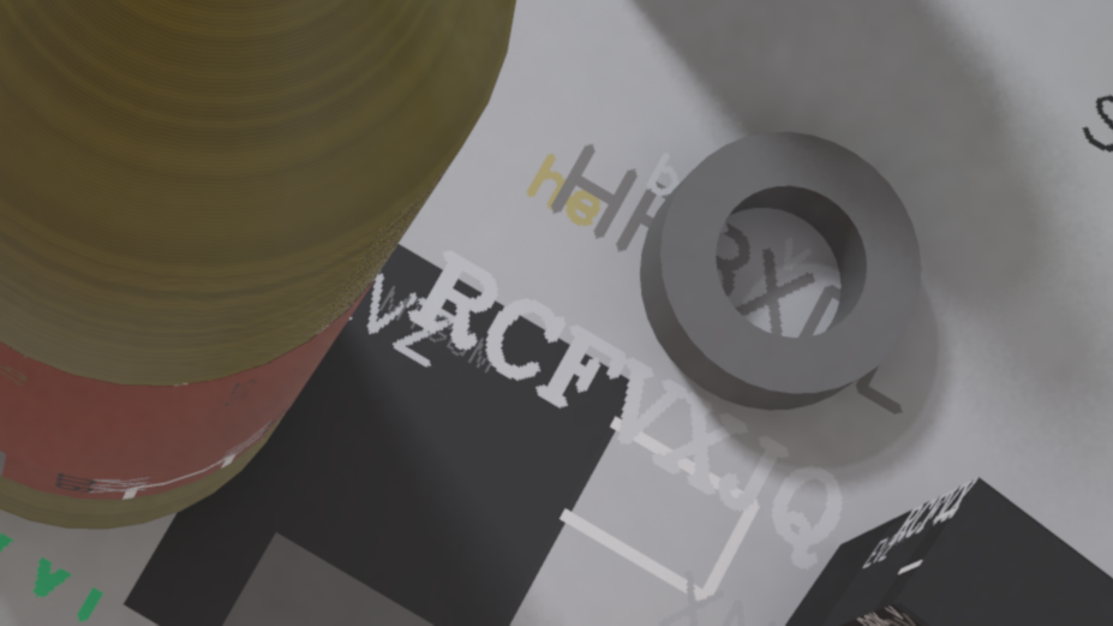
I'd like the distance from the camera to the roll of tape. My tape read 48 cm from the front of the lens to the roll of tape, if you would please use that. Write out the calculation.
Depth = 48.0 cm (your figure)
Answer: 48.0 cm
